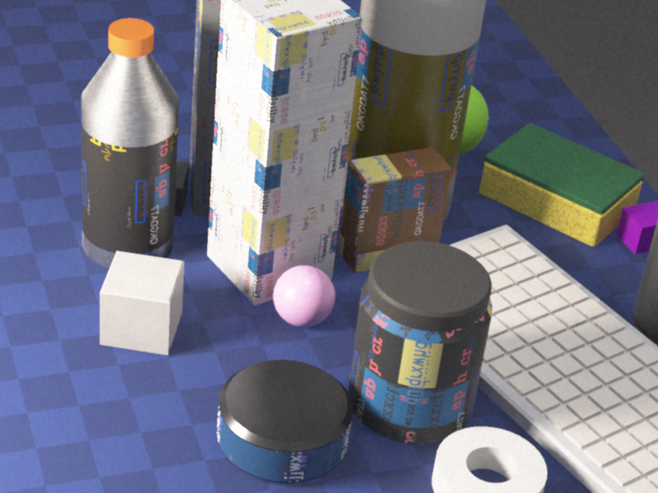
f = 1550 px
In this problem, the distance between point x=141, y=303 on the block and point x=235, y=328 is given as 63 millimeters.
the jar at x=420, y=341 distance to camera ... 714 millimeters
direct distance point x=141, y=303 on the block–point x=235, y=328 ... 63 millimeters
